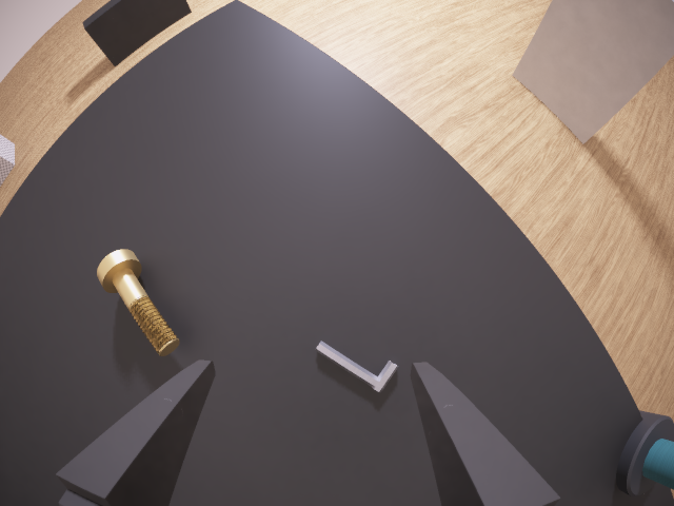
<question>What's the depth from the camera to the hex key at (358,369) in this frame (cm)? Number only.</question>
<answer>19.4</answer>
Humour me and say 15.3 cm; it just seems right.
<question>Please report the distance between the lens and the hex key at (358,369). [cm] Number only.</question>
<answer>19.4</answer>
